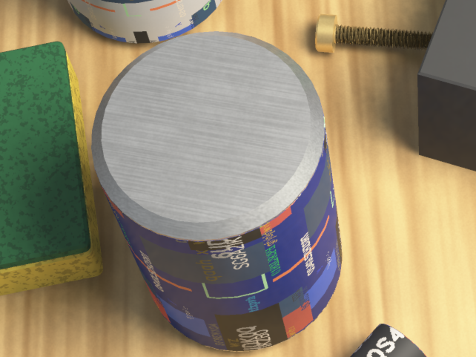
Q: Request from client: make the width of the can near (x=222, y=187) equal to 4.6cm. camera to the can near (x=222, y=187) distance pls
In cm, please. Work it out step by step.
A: Real span ≈ 7.3 cm
Edges: (124, 237), (327, 144)
Apparent span = √((327 - 124)² + (237 - 144)²) = 223 px
Focal length ≈ 1490 px
Distance = focal length · real span / apparent span = 1490 · 7.3 / 223 = 48.8 cm
